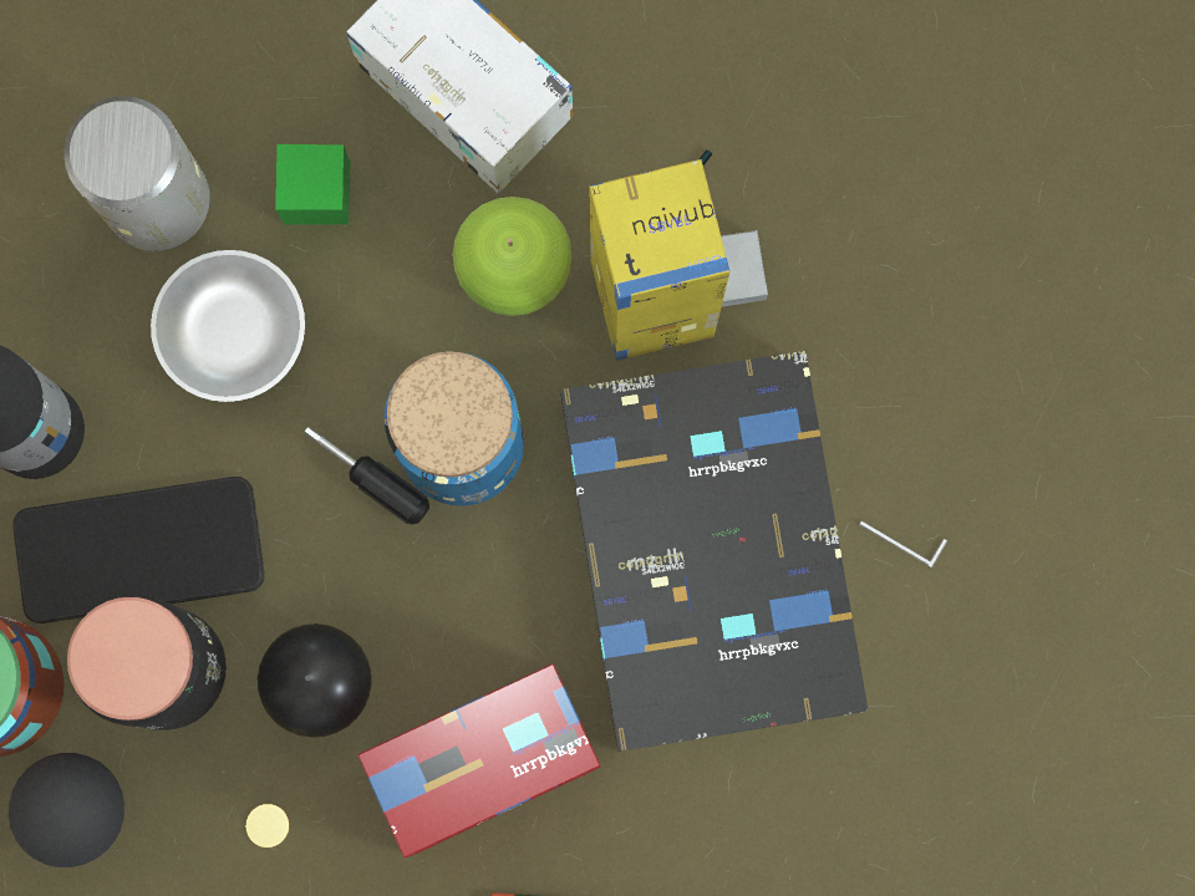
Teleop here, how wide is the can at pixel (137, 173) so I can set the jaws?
roughly 0.2 ft
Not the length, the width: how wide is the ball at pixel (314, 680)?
roughly 0.2 ft
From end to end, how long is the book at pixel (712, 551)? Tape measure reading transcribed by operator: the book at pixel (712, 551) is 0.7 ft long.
0.7 ft
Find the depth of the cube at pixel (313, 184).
roughly 4.9 ft
